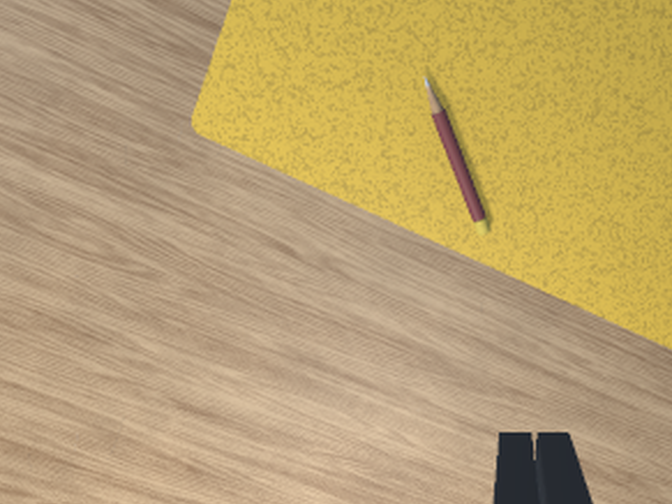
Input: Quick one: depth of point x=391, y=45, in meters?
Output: 0.406 metres
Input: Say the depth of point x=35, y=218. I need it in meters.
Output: 0.474 metres
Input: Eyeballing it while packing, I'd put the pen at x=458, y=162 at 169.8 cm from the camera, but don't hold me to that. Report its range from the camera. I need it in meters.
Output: 0.411 metres
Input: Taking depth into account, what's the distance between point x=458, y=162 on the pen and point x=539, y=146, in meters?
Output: 0.053 metres
